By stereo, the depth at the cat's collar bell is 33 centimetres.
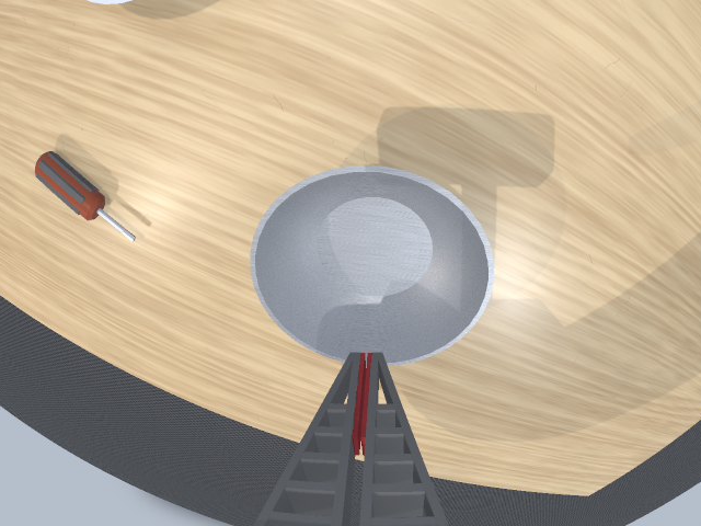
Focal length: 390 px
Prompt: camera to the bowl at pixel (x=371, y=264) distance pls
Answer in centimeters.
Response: In camera coordinates, the bowl at pixel (x=371, y=264) has a depth of 23 centimetres.

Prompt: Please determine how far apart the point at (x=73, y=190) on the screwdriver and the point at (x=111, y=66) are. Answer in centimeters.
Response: The Euclidean distance from the point at (x=73, y=190) on the screwdriver to the point at (x=111, y=66) measures 8 centimetres.

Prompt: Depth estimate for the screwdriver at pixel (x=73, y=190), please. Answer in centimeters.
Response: The screwdriver at pixel (x=73, y=190) has a depth from the camera of 21 centimetres.

